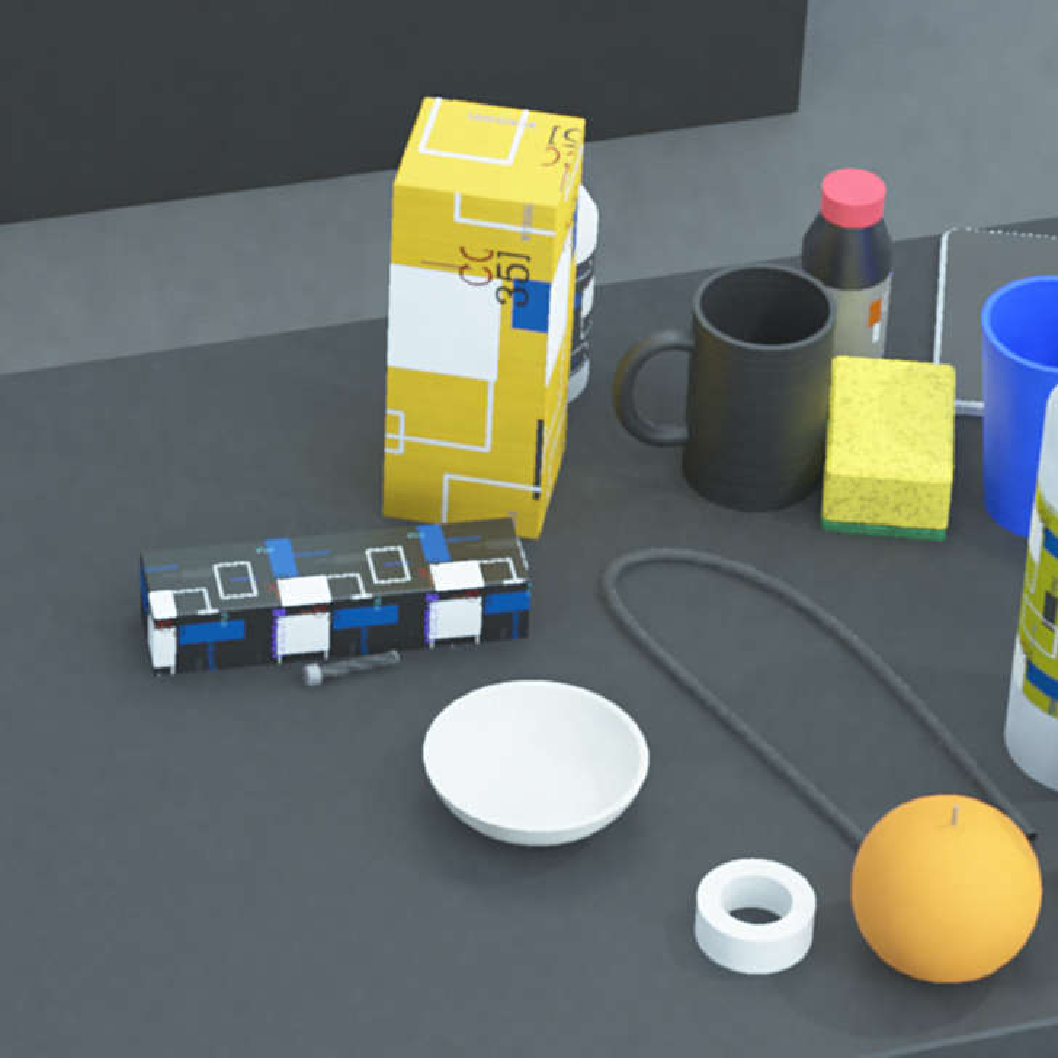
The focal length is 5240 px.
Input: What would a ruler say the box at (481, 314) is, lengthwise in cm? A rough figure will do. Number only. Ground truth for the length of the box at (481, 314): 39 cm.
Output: 39
